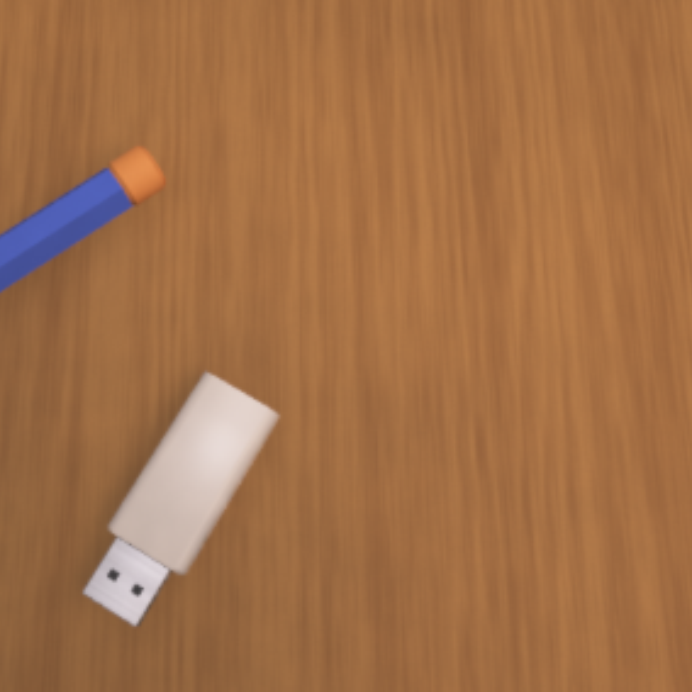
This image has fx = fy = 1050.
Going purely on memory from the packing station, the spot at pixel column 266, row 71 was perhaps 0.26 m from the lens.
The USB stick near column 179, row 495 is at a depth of 0.198 m.
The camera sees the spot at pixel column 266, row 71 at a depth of 0.229 m.
